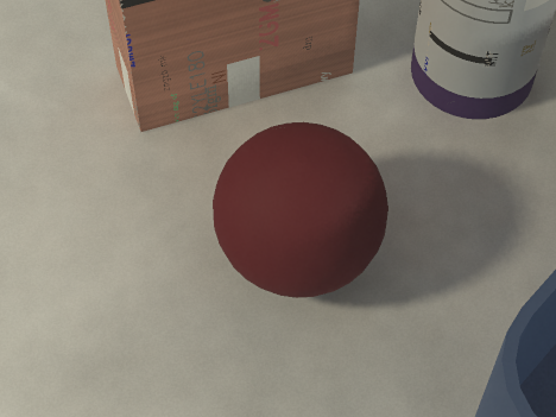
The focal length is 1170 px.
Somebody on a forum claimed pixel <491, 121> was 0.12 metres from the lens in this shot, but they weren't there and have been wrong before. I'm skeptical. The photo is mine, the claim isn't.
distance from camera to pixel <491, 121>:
0.51 metres
